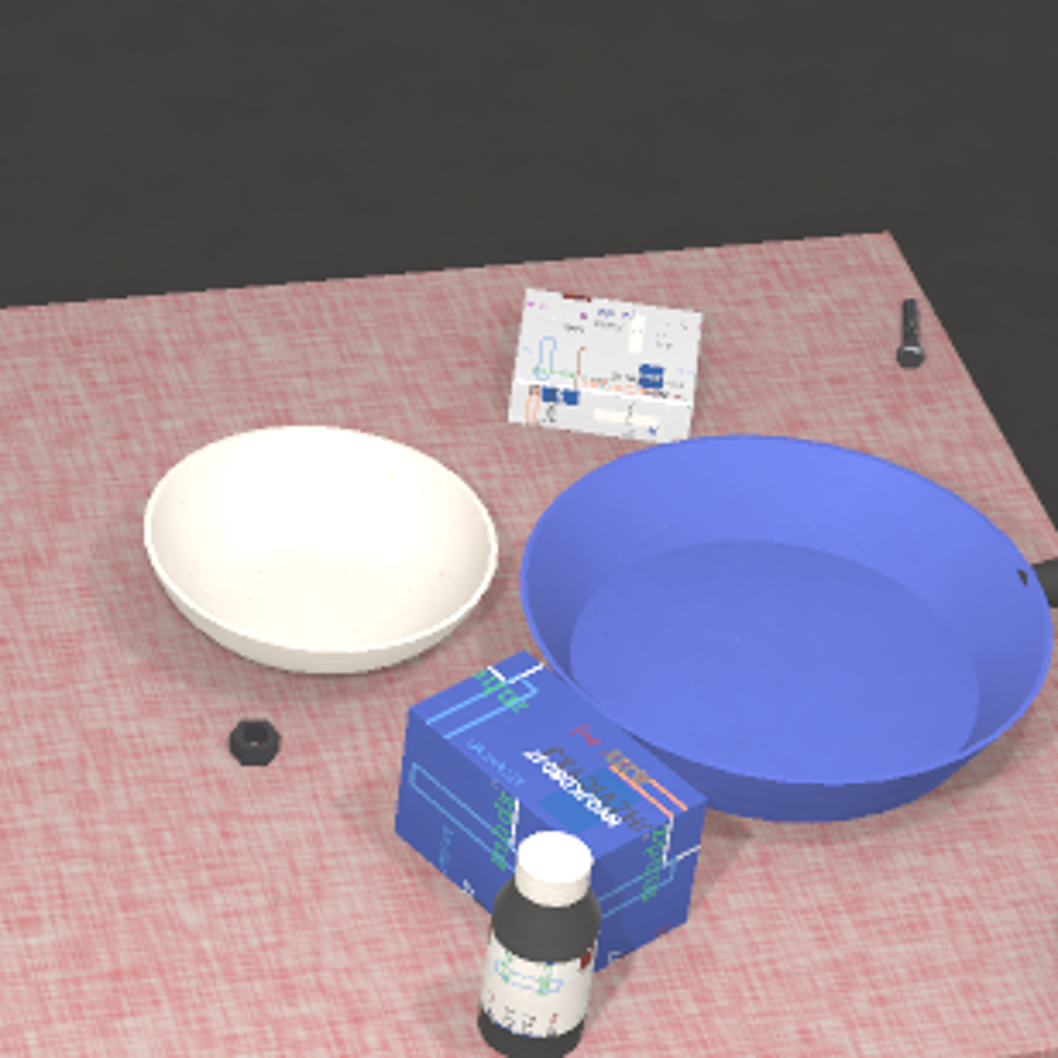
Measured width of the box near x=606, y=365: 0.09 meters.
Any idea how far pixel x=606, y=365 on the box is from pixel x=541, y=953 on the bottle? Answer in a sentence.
In the real scene, pixel x=606, y=365 on the box and pixel x=541, y=953 on the bottle are separated by 0.47 meters, point to point.
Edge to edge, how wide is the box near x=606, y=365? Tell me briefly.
In reality, the box near x=606, y=365 is 0.09 meters wide.
